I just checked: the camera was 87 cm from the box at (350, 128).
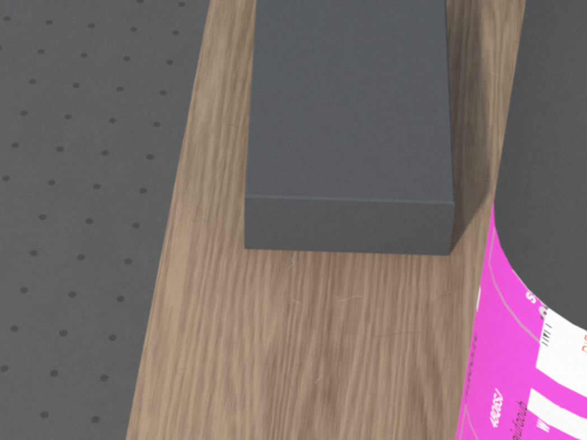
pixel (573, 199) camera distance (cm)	54.8
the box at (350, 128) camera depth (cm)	87
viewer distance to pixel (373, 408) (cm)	81
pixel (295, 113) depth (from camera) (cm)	87.6
